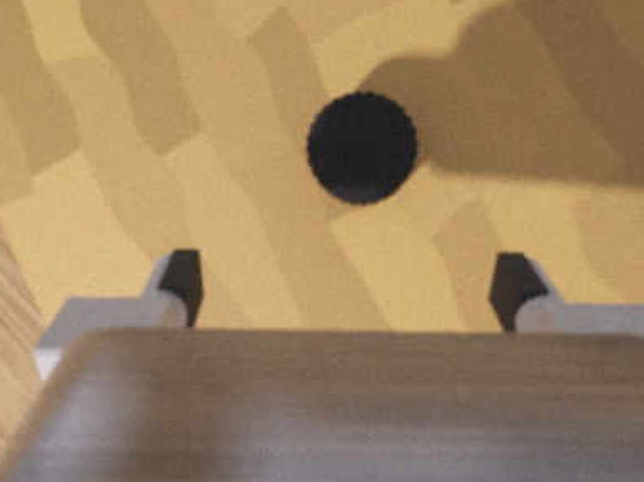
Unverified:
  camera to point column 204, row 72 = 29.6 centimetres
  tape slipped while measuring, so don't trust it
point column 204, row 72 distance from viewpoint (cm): 22.1
